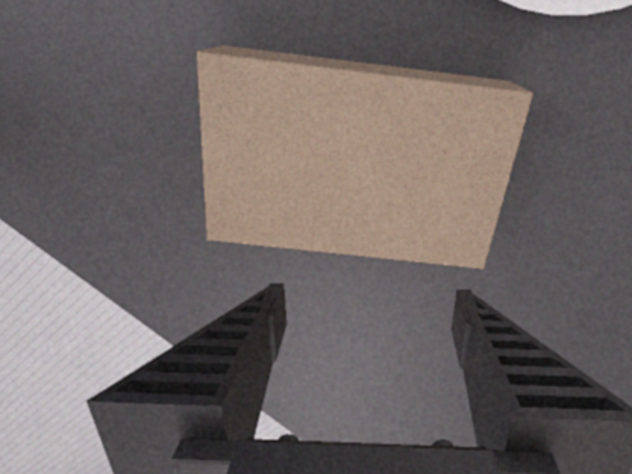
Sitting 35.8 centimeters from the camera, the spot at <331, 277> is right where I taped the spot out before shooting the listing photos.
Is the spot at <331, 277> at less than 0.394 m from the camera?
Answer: Yep
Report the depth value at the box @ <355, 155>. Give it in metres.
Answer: 0.251
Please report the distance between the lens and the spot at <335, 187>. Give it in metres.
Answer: 0.264
